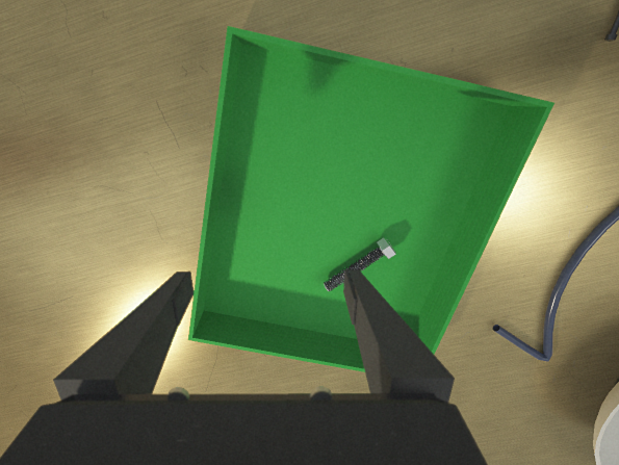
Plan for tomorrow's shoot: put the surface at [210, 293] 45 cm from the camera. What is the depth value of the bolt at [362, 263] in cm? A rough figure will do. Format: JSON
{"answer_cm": 21}
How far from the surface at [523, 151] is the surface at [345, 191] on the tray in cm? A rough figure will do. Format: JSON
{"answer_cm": 9}
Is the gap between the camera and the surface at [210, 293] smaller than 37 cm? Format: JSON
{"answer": true}
